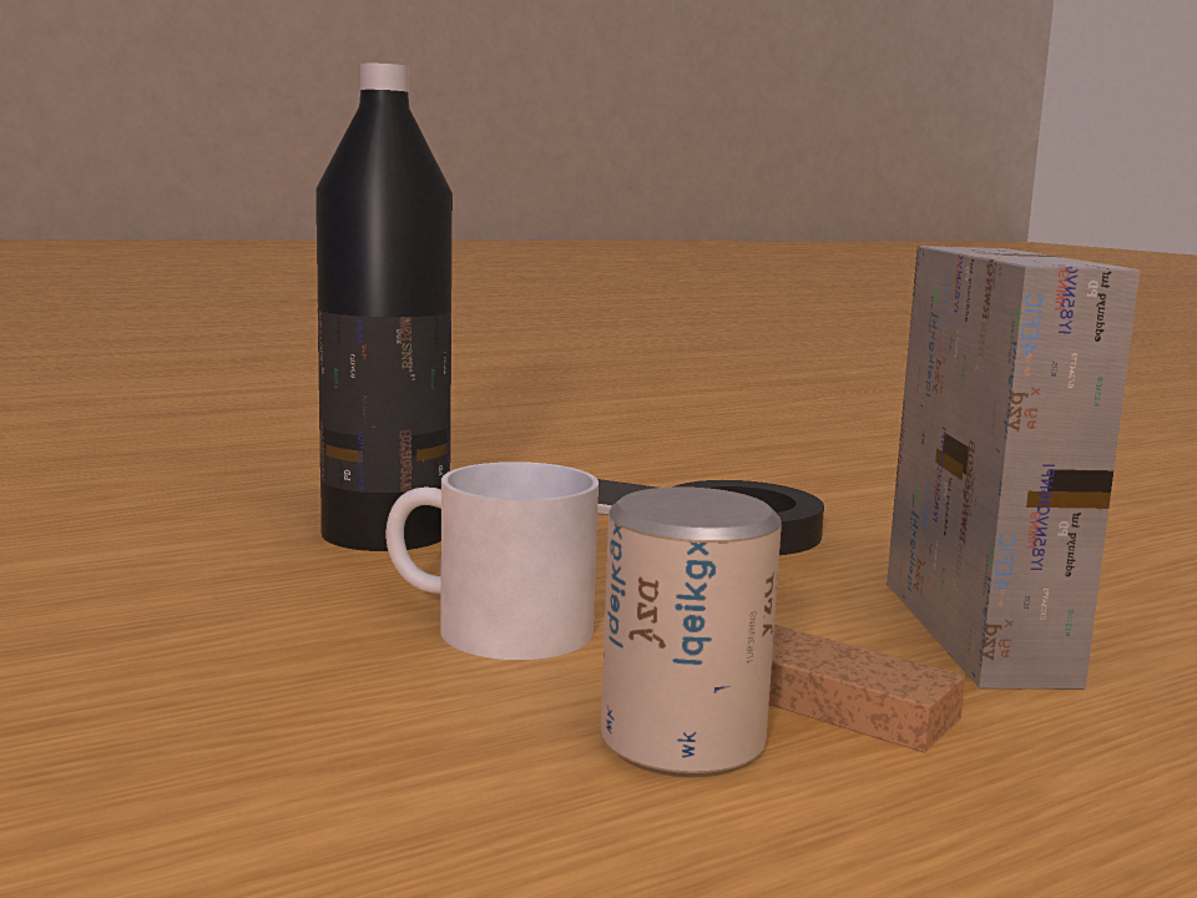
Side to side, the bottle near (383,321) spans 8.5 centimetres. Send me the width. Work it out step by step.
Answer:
True size ≈ 8.5 cm (from the question)
Answer: 8.5 cm
